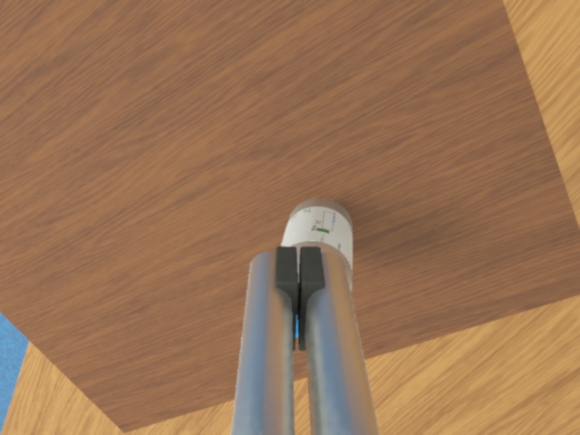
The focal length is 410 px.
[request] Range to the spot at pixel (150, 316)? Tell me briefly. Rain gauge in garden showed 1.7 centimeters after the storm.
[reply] 39.8 centimeters or so.
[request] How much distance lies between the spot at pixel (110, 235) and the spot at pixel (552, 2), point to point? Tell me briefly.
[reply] Approximately 36.1 centimeters.
